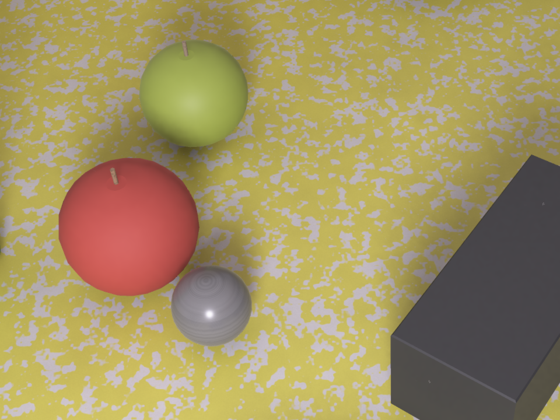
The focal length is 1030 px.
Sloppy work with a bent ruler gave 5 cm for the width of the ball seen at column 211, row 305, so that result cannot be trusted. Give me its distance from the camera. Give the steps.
Actual size ≈ 4.2 cm
Endpoints: (171, 305), (251, 305)
Size in the image = 251 − 171 = 80 px
Distance = focal length × actual size / size in the image = 1030 × 4.2 / 80 = 54.1 cm
